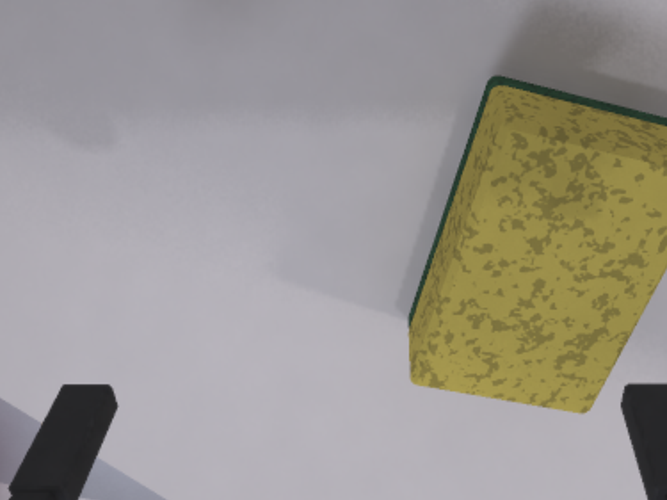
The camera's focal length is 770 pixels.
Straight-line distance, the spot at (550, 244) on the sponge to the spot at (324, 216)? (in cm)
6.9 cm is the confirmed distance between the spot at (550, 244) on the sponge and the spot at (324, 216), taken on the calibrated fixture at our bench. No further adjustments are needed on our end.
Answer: 6.9
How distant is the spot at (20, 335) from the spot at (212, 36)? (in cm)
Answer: 12.3
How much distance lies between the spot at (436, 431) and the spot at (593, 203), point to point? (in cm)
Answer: 12.3
